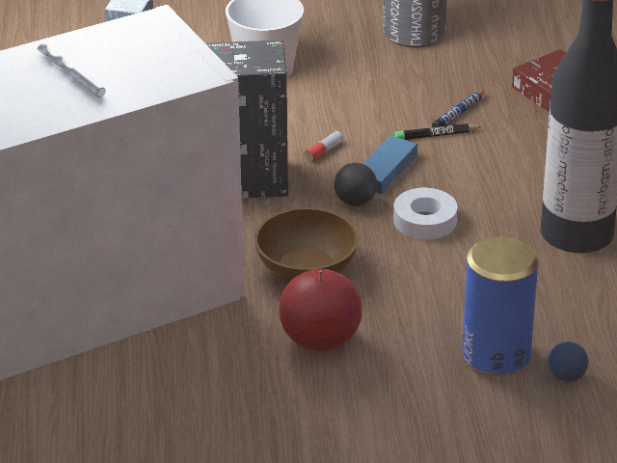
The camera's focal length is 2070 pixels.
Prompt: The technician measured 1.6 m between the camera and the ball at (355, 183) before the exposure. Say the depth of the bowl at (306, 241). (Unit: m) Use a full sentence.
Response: Relative to the camera, the bowl at (306, 241) sits at a depth of 1.58 m.

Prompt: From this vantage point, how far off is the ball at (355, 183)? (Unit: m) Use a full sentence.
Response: The ball at (355, 183) sits 1.6 m from the camera.

